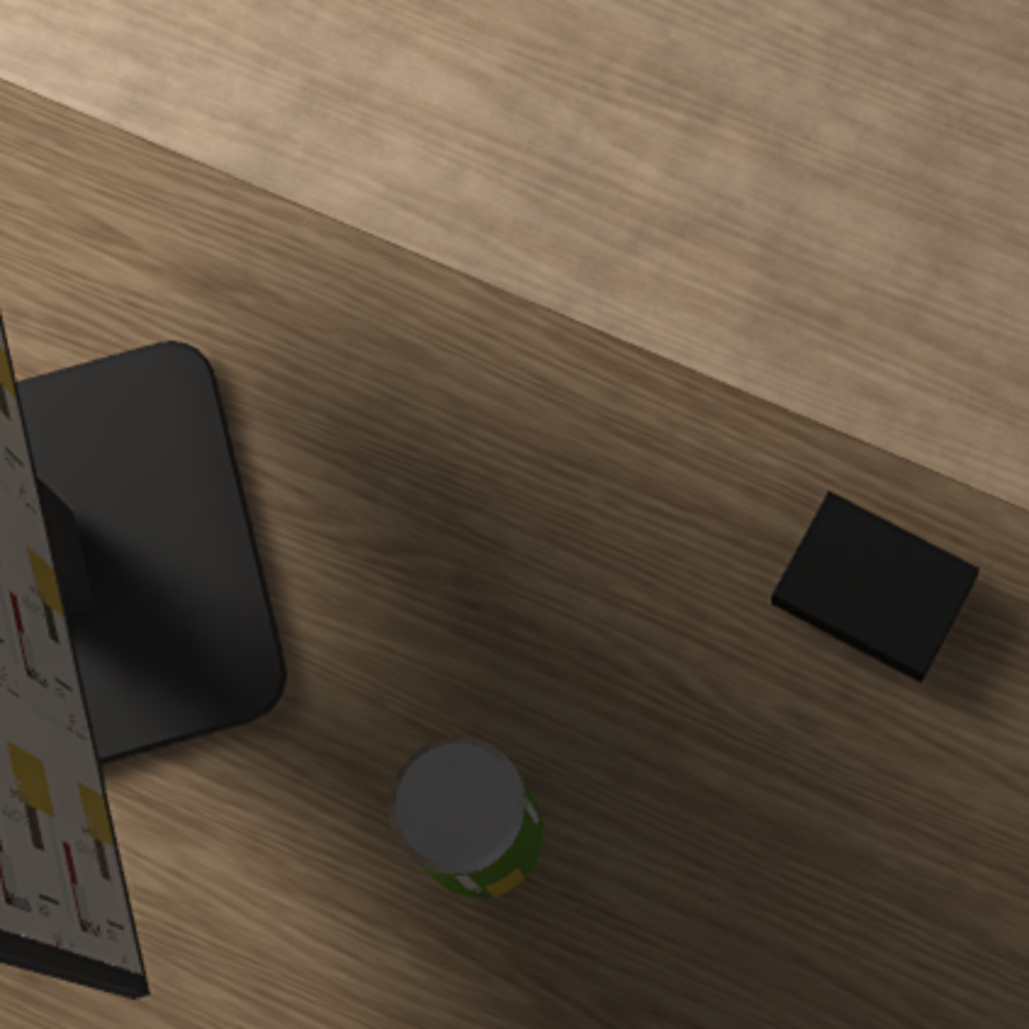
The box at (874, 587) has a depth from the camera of 1.35m.
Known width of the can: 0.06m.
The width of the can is 0.06m.
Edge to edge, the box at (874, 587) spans 0.09m.
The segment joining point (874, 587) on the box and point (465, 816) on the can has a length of 0.25m.
